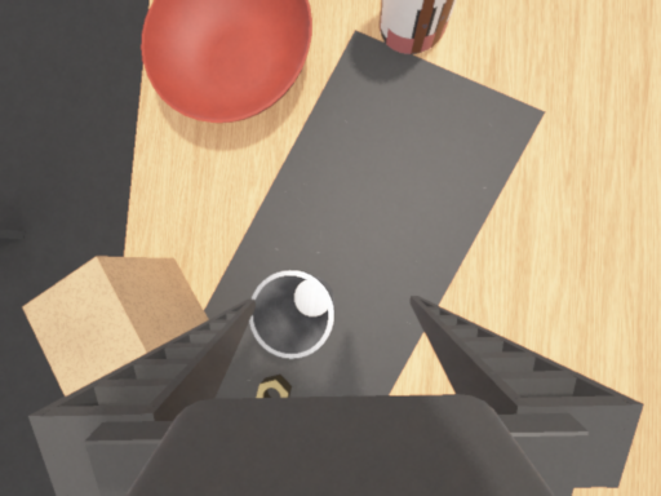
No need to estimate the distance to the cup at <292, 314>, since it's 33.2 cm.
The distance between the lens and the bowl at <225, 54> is 38.8 cm.
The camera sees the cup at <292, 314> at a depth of 33.2 cm.
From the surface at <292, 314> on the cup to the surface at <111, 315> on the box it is 18 cm.
